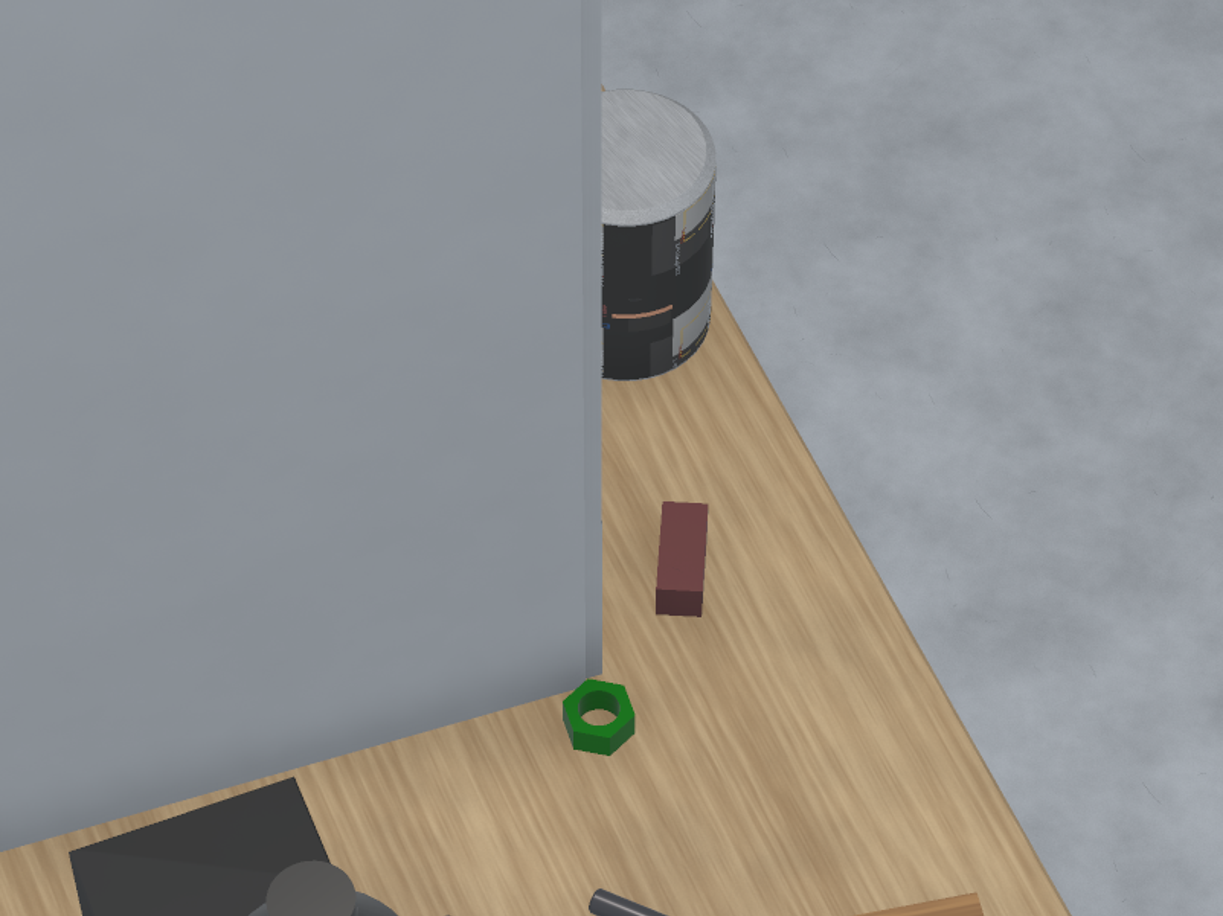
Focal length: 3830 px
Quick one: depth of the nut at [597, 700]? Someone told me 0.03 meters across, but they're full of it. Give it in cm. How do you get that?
Physical size ≈ 2.8 cm
Edge pixels: (563, 717), (635, 717)
Size in pixels = 635 − 563 = 72 px
Distance = focal length × physical size ÷ size in pixels = 3830 × 2.8 ÷ 72 = 148.9 cm
